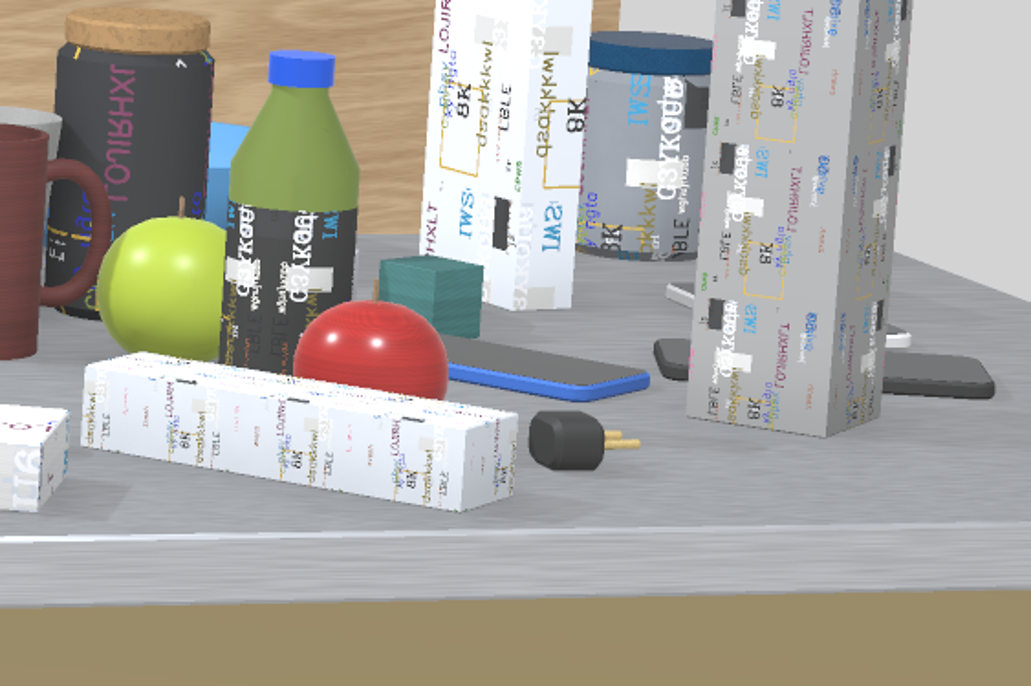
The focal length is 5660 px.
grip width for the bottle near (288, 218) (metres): 0.06
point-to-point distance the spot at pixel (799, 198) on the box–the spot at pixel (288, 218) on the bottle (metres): 0.24
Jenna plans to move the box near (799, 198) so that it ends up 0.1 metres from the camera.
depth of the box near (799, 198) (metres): 2.59
